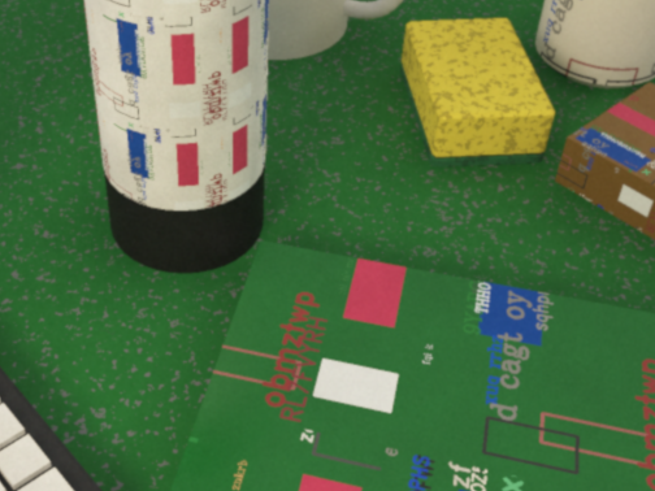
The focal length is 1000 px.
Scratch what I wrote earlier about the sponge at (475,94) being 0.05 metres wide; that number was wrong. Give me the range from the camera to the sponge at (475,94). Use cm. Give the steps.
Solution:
Actual span ≈ 7.1 cm
Edges: (408, 94), (542, 89)
Span in the image = √((542 − 408)² + (94 − 89)²) = 134 px
Distance = focal length × actual span / span in the image = 1000 × 7.1 / 134 = 53.0 cm
